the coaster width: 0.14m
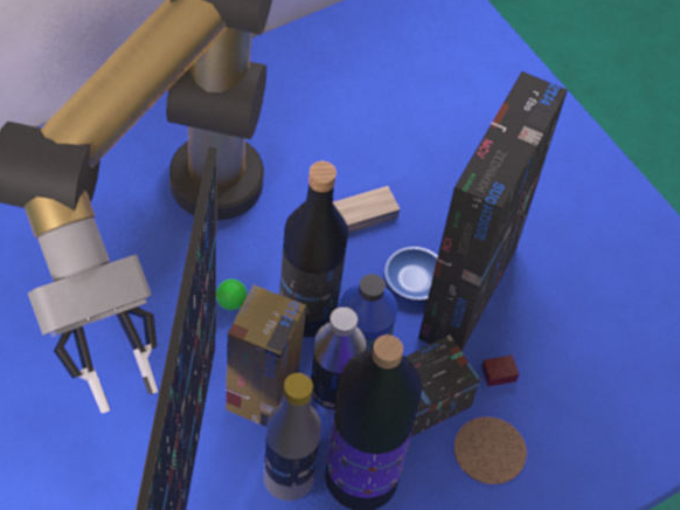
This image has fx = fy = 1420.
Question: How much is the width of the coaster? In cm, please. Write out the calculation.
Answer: Physical size = 14.0 cm, as given
There's nothing to calculate: the width is 14.0 cm.
